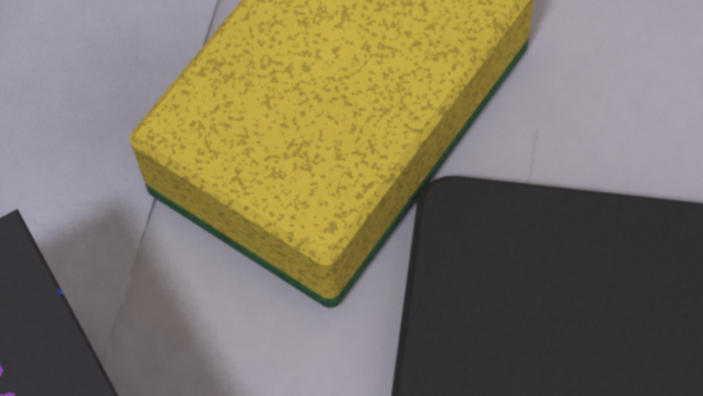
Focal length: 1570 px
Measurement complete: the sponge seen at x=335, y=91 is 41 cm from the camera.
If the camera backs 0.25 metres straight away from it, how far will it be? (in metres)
0.66 metres
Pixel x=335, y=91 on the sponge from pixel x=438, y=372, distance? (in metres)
Roughly 0.077 metres
